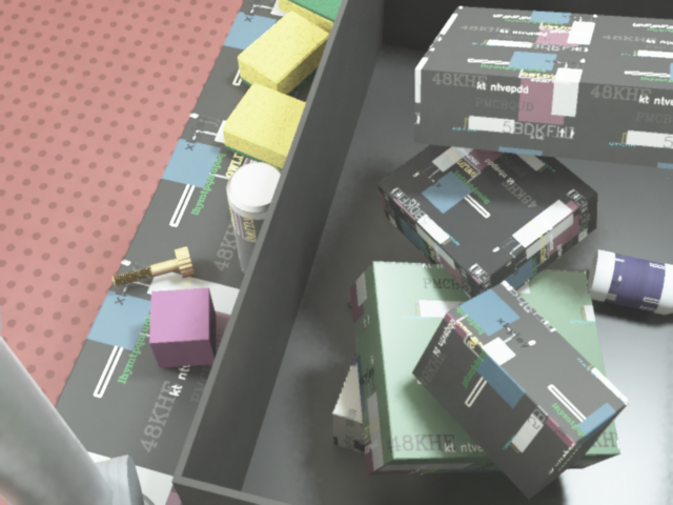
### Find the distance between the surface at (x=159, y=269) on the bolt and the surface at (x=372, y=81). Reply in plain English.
32.4 centimetres or so.

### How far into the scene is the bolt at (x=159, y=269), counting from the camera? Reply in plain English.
Depth: 94 centimetres.

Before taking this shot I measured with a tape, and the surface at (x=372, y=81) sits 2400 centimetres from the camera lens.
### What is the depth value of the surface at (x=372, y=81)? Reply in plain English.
Roughly 107.9 centimetres. The 2400 centimetres figure must have the wrong number or unit.

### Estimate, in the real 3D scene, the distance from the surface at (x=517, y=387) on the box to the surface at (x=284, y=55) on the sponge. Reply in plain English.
53.1 centimetres

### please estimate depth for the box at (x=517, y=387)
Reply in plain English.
Maybe 65.1 centimetres.

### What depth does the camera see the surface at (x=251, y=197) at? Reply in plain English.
Maybe 84.3 centimetres.

